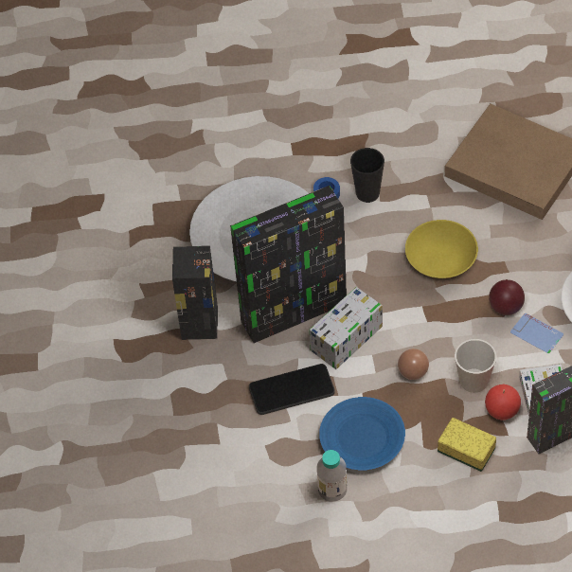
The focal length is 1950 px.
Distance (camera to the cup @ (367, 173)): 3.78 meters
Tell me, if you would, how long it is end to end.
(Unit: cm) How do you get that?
Distance ≈ 378.0 cm (your figure)
Edge pixels: (367, 148), (367, 202)
Size in the image = 202 - 148 = 54 px
Real size = distance * size in the image / focal length = 378.0 * 54 / 1950 = 10.5 cm
